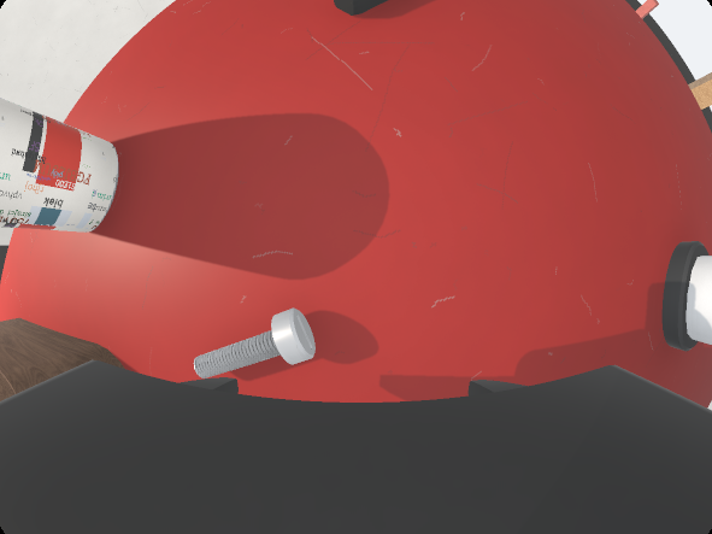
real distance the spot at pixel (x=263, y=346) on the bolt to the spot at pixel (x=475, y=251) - 0.1 m
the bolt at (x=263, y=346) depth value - 0.11 m
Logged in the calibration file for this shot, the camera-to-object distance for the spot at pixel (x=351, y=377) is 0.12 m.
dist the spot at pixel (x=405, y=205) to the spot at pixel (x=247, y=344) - 0.09 m
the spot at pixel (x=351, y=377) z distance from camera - 0.12 m
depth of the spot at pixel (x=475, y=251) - 0.12 m
